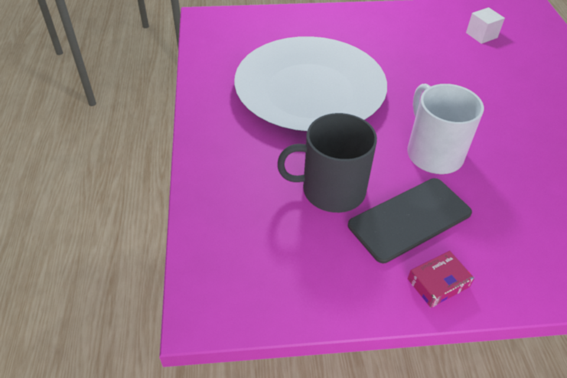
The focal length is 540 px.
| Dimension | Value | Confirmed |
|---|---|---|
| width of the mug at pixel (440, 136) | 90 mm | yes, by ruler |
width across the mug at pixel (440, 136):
90 mm
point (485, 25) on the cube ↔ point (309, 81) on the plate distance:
385 mm
